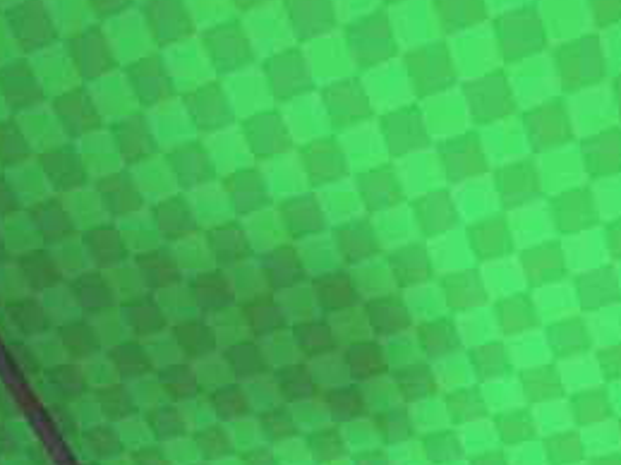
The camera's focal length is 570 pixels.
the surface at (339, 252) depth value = 7 inches
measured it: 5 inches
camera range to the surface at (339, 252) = 5 inches
